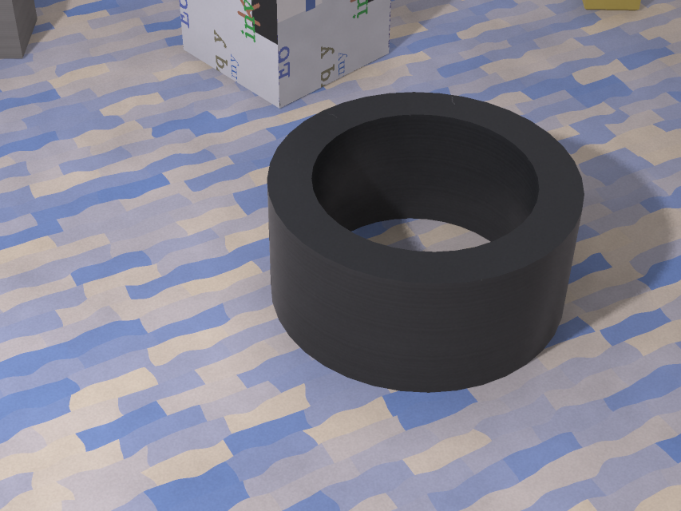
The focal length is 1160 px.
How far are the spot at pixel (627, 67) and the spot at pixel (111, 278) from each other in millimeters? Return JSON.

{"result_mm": 262}

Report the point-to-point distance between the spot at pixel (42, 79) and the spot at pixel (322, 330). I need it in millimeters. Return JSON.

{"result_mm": 217}

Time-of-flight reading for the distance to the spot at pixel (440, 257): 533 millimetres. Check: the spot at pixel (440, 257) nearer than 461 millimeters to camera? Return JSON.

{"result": false}

